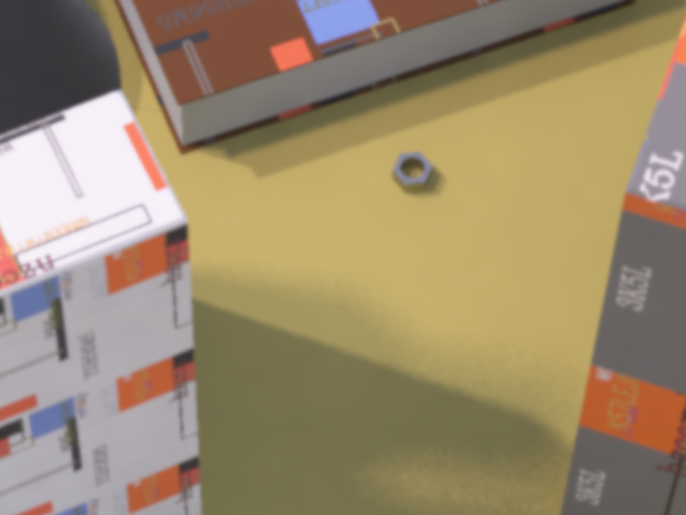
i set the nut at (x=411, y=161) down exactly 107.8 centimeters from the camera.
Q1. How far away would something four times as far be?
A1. 431.2 centimeters

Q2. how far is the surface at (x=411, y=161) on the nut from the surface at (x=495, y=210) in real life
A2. 3.3 centimeters

